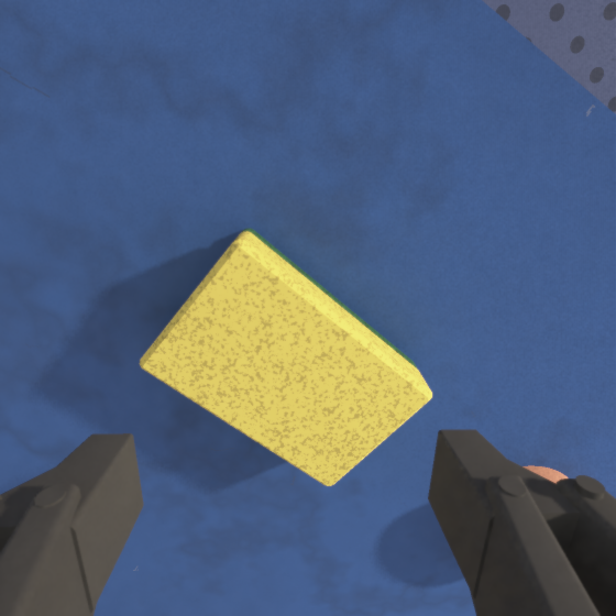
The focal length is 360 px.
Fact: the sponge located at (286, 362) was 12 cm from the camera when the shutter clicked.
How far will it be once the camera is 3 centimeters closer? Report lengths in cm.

9

